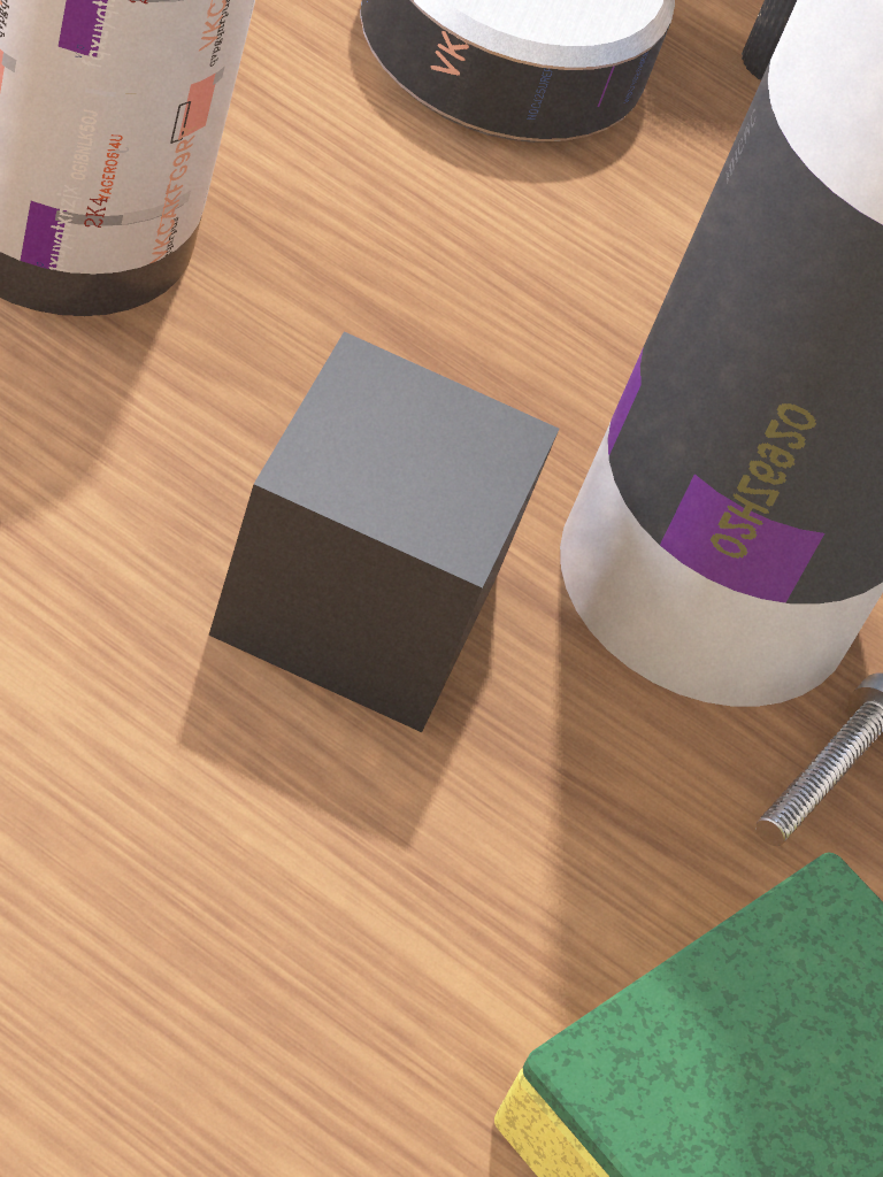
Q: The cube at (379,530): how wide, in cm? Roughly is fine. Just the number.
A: 6
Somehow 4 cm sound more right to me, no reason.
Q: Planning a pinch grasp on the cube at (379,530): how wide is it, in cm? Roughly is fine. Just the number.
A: 6
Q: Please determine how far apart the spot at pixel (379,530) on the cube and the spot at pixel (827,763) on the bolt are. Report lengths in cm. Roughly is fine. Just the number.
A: 12
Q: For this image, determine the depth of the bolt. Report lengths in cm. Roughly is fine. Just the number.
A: 61
